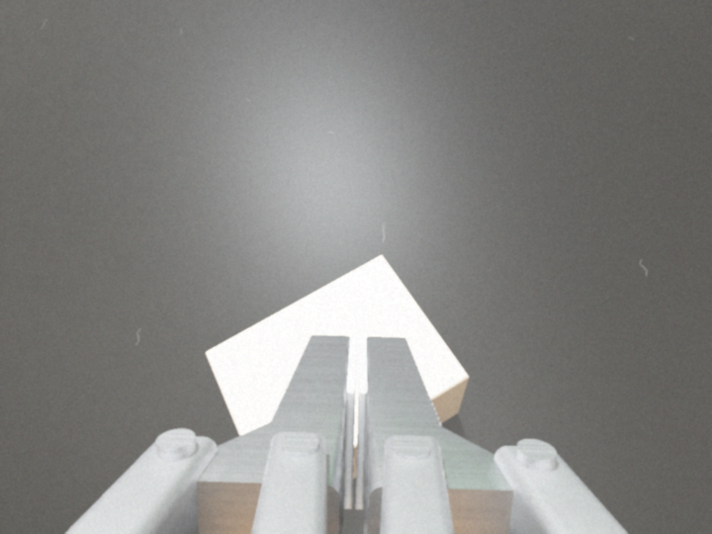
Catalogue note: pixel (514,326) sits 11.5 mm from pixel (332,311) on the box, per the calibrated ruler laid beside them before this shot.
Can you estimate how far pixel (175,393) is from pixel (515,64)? 33.8cm
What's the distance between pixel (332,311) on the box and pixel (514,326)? That 11.5 mm doesn't fit this picture. I'd estimate 11.5cm.
